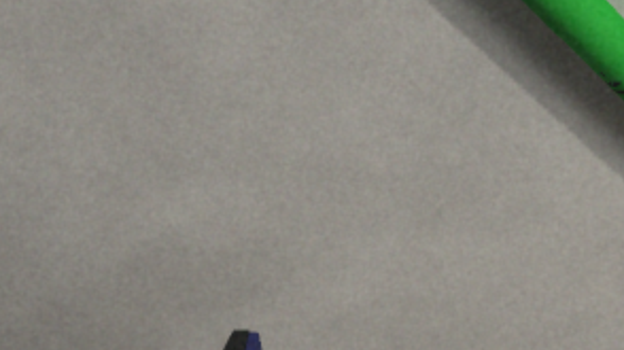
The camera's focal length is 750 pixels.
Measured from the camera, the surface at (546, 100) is 0.202 m away.
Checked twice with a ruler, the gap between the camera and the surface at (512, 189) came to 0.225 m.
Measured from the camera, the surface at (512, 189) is 0.225 m away.
